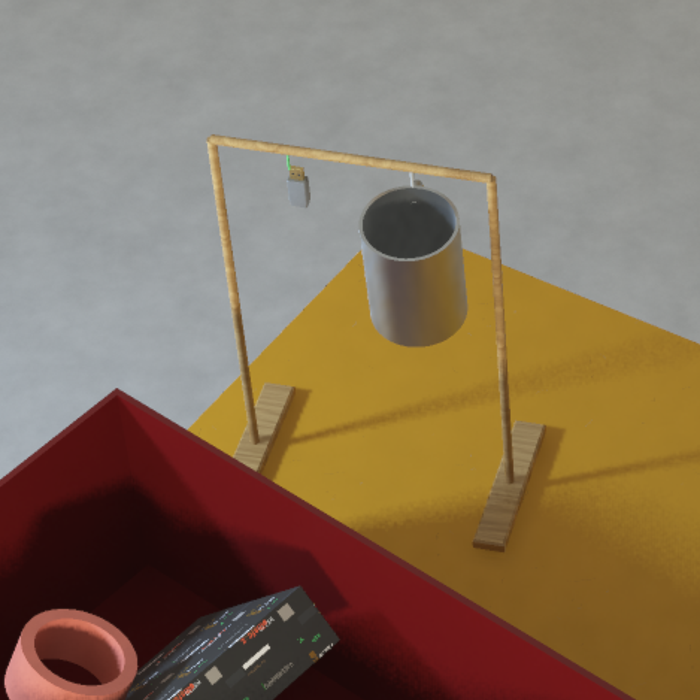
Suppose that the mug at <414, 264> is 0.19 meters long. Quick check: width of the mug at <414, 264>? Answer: 0.12 meters
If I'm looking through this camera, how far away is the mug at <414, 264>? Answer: The camera is 3.76 meters from the mug at <414, 264>.
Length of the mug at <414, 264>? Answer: According to the information above, 0.19 meters.
